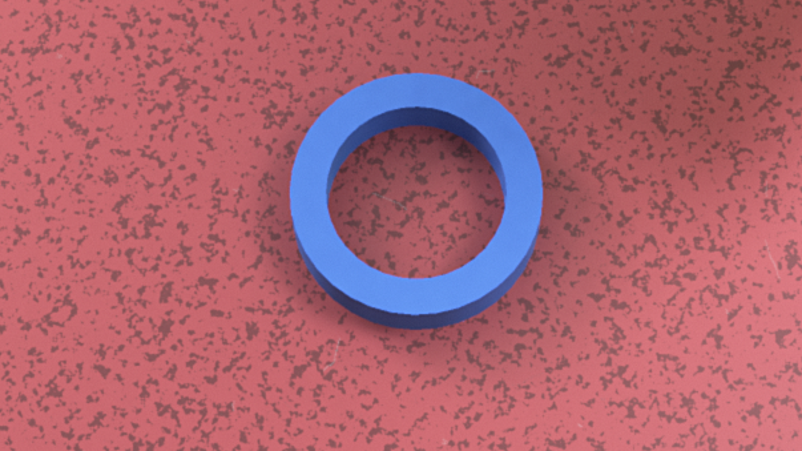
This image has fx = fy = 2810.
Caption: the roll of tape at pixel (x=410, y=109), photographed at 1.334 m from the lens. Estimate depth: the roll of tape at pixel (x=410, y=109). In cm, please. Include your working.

Depth ~ 133.4 cm, as given
There's nothing to calculate: the depth is 133.4 cm.
